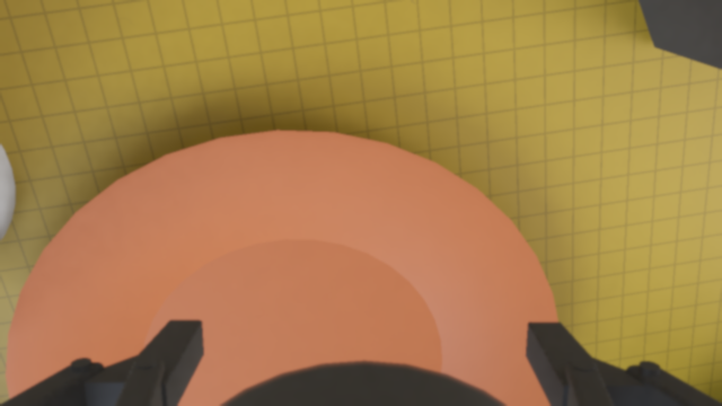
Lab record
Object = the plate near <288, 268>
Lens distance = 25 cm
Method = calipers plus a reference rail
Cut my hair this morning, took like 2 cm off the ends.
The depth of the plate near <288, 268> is 25 cm.
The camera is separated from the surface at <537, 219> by 26 cm.
